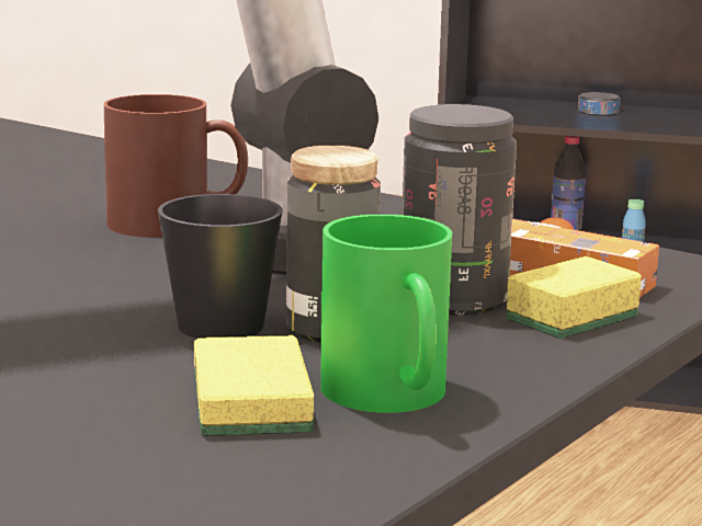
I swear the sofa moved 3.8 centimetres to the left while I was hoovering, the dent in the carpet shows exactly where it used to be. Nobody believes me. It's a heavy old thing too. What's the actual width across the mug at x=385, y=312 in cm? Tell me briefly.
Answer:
The mug at x=385, y=312: about 7.9 centimetres.
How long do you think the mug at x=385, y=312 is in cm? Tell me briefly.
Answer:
Maybe 13.3 centimetres.
